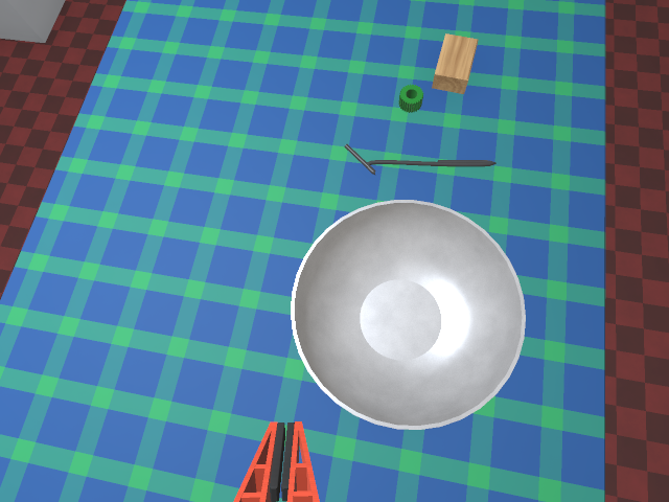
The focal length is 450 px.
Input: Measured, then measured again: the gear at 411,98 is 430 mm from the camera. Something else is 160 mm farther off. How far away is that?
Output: 590 mm
